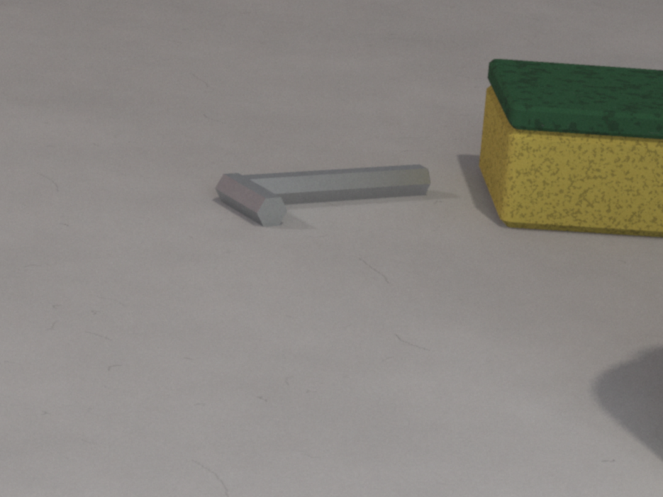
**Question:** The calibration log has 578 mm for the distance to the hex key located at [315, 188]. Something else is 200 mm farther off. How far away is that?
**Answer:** That would be 778 mm.

